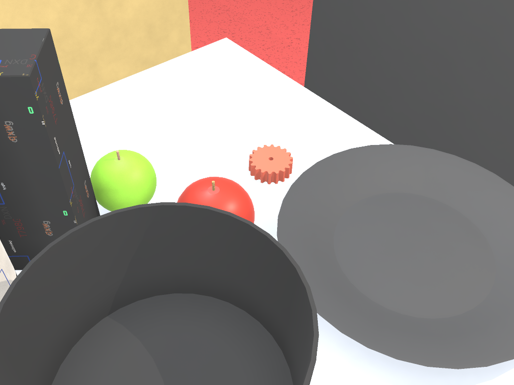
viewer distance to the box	38.3 cm
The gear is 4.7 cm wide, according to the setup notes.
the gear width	4.7 cm
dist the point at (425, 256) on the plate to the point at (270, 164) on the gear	18.4 cm
